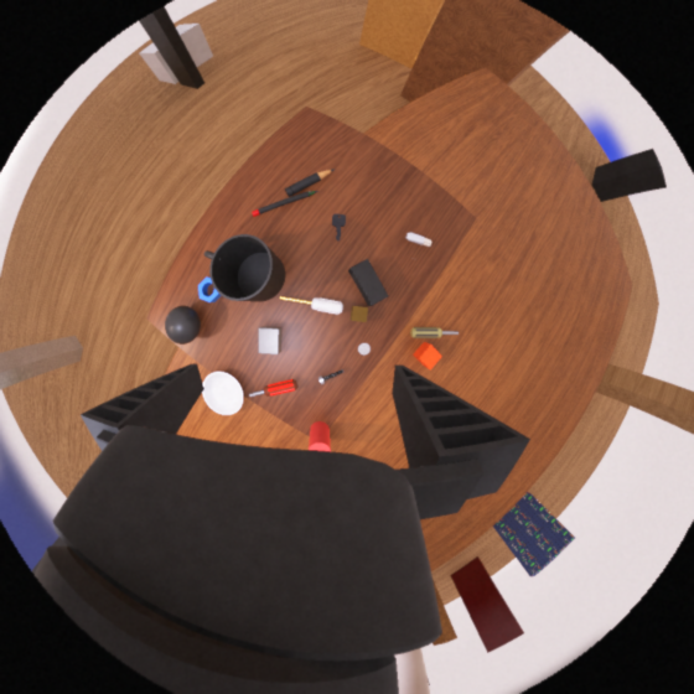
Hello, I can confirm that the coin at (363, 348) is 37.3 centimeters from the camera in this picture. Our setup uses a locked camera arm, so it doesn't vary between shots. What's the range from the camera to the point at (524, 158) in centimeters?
33.5 centimeters.
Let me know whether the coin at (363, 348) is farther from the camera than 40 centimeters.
No.
